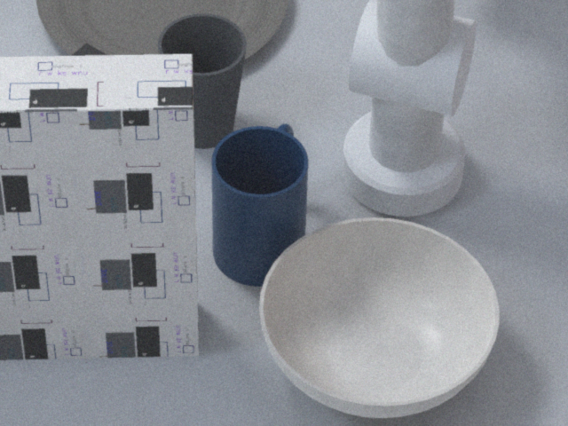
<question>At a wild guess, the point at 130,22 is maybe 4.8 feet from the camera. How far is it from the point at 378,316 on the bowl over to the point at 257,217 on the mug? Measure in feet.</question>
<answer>approximately 0.4 feet</answer>
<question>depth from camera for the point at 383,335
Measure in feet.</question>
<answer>approximately 5.3 feet</answer>
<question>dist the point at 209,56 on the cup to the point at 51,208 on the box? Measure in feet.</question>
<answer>approximately 1.1 feet</answer>
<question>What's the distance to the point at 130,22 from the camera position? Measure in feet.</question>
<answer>approximately 6.1 feet</answer>
